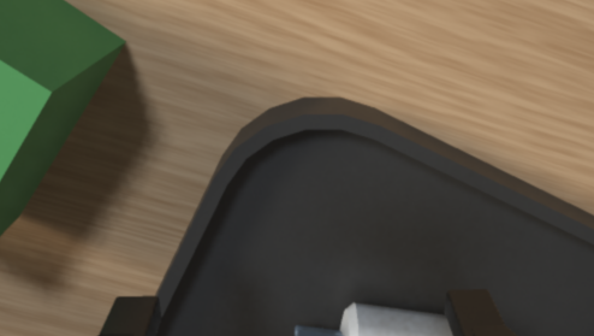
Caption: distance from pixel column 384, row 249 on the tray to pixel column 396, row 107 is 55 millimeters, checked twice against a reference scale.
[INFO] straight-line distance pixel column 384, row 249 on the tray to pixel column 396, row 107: 55 millimeters
